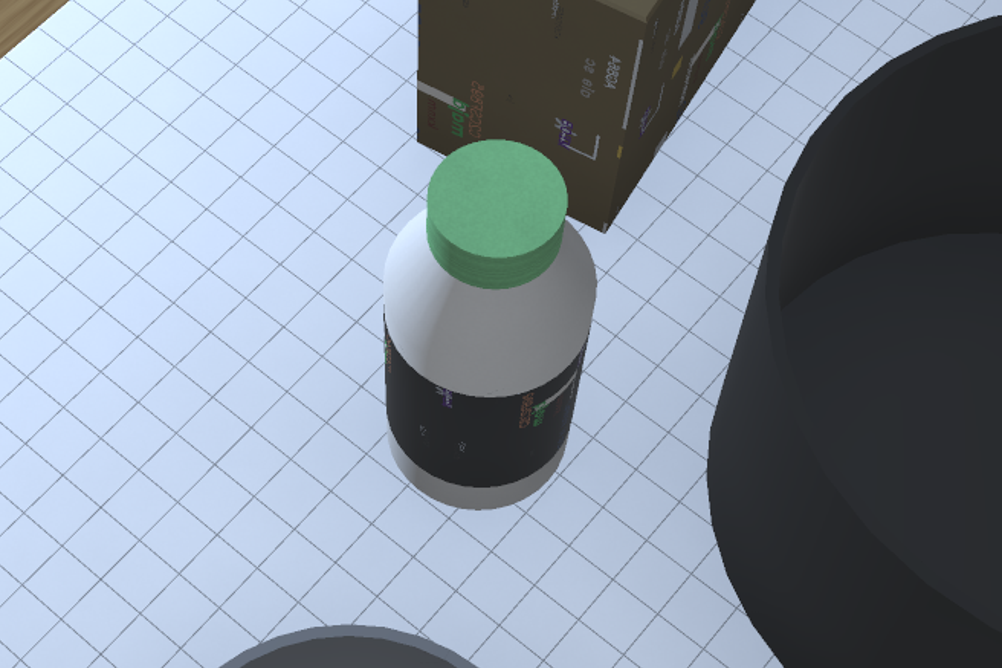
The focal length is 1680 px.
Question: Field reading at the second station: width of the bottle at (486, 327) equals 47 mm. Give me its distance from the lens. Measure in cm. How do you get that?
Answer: Real size: about 4.7 cm (your figure)
Opposite edges: (384, 324), (590, 324)
Size in pixels = 590 - 384 = 206 px
Distance = focal length * real size / size in pixels = 1680 * 4.7 / 206 = 38.3 cm
